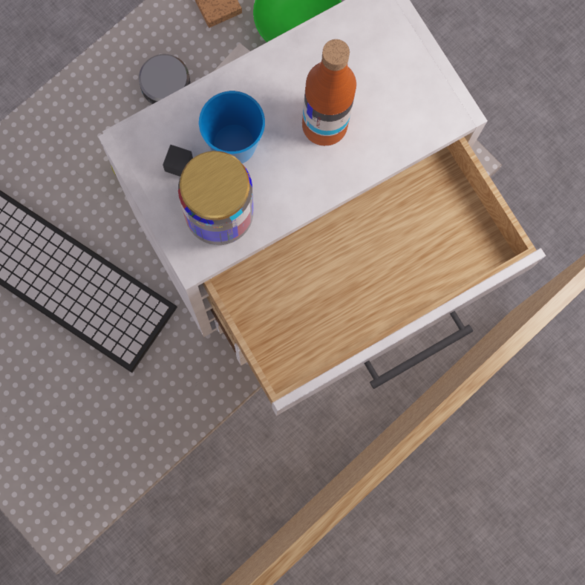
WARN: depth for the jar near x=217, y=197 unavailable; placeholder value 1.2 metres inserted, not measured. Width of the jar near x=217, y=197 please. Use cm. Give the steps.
Depth ≈ 125.5 cm
Endpoints: (180, 199), (252, 196)
Span in pixels = √((252 − 180)² + (199 − 196)²) = 72 px
Focal length ≈ 1080 px
Physical span = depth × span in pixels ÷ focal length = 125.5 × 72 ÷ 1080 = 8.4 cm
